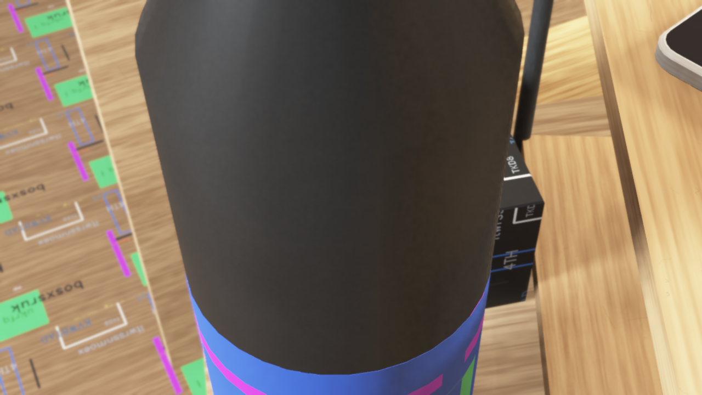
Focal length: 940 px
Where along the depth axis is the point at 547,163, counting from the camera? The camera is 49.3 centimetres from the point at 547,163.
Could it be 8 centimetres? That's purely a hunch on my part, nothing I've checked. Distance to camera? The depth is 49.3 centimetres.
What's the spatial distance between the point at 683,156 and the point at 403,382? roughly 10.6 centimetres
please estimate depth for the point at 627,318 42.5 centimetres.
